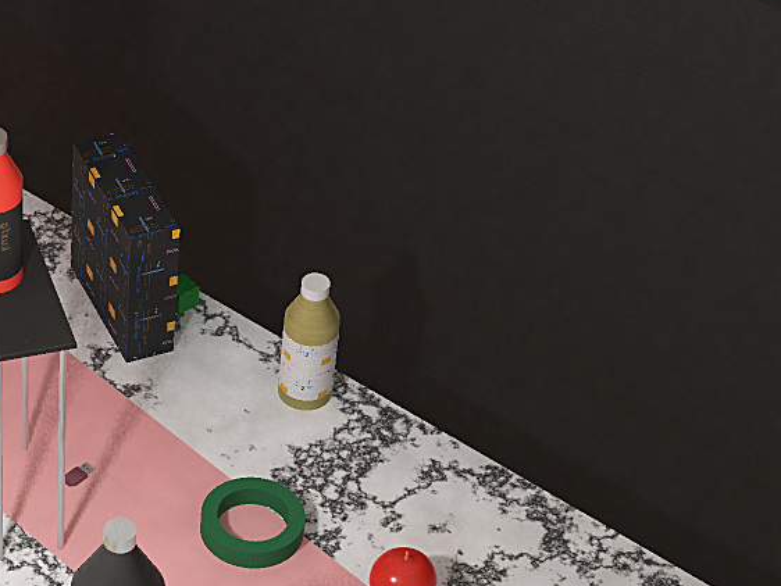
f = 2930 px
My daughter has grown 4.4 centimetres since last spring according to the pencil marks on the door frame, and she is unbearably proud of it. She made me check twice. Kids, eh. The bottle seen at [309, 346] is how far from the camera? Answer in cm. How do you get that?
Physical size ≈ 5.8 cm
Endpoints: (282, 339), (336, 344)
Apparent size = √((336 − 282)² + (344 − 339)²) = 54 px
Distance = focal length × physical size ÷ apparent size = 2930 × 5.8 ÷ 54 = 314.7 cm
